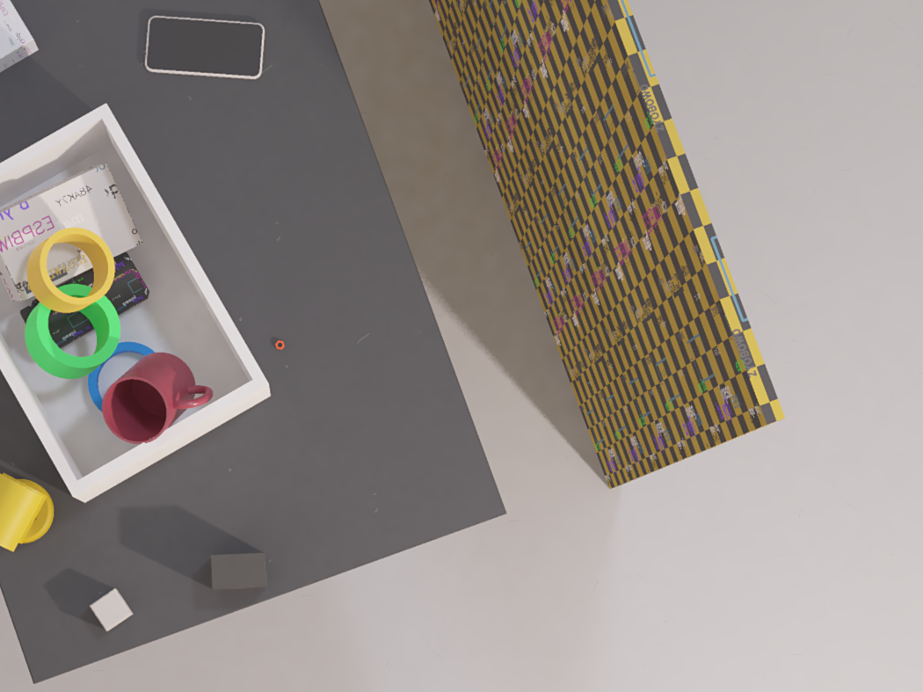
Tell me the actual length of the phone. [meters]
0.14 m
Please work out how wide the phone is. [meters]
0.07 m
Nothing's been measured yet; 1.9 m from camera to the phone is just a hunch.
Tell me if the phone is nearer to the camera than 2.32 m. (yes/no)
no
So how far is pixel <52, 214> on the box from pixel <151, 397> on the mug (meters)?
0.25 m
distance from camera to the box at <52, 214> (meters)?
3.17 m
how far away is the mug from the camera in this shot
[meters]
3.18 m
